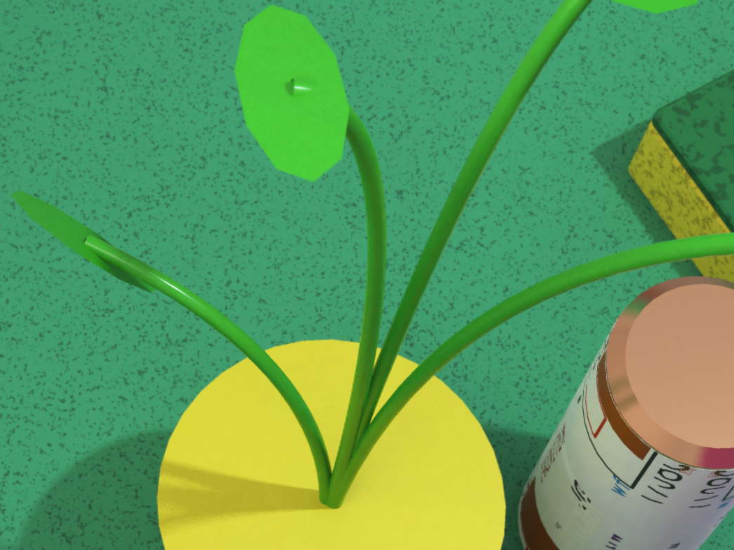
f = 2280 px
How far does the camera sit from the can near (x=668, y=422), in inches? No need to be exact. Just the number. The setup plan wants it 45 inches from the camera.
22
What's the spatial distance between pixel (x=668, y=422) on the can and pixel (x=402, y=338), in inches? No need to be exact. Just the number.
4
